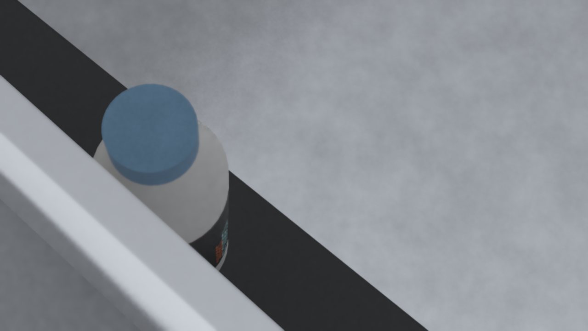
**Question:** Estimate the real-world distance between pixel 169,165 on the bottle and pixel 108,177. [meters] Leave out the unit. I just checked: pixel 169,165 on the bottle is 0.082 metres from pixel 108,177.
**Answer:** 0.082

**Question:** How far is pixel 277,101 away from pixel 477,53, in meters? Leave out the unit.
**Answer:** 0.315

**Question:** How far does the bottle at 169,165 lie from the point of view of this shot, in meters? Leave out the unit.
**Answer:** 0.264

